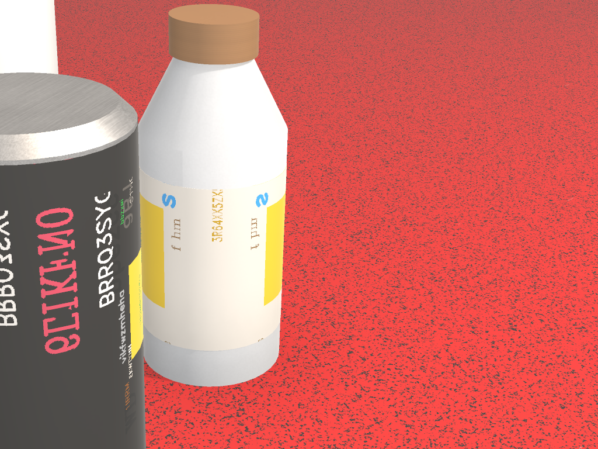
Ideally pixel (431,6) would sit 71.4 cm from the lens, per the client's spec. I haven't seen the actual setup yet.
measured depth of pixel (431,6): 97.2 cm.
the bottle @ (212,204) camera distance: 33.3 cm.
